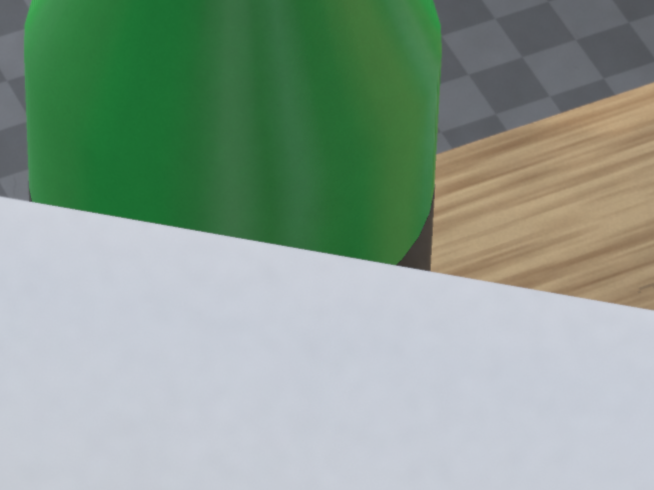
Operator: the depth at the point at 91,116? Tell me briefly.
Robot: Measured from the camera, the point at 91,116 is 837 mm away.
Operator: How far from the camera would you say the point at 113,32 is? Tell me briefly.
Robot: The range from the camera to the point at 113,32 is 829 mm.
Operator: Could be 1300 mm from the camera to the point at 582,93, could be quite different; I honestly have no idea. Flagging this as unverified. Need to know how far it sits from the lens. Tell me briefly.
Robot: The camera sees the point at 582,93 at a depth of 2007 mm.
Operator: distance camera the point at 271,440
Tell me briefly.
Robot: The point at 271,440 is at a depth of 458 mm.
